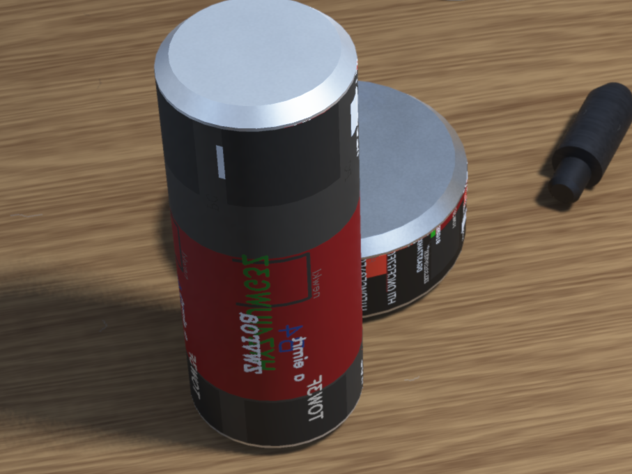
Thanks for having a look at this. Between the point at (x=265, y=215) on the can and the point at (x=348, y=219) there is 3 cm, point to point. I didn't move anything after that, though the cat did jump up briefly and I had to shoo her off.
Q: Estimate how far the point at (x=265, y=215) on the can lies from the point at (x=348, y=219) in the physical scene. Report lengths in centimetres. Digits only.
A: 3
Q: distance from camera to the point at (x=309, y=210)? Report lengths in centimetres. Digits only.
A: 51.3
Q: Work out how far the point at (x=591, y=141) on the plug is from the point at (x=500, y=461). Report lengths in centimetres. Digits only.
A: 12.8
